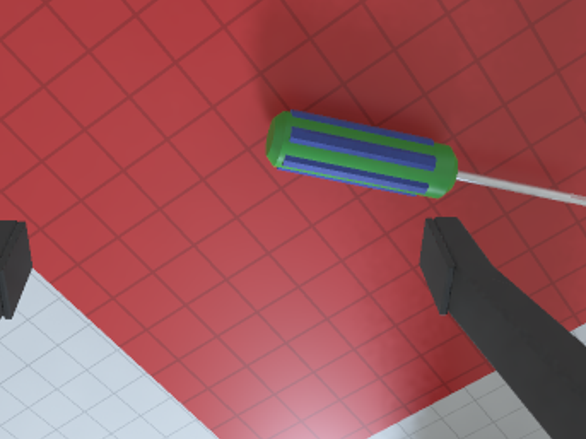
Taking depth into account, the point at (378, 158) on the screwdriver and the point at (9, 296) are 135 millimeters apart.
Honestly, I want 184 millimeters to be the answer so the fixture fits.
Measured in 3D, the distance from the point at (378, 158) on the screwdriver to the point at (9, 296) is 135 millimeters.
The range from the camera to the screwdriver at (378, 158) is 243 millimeters.
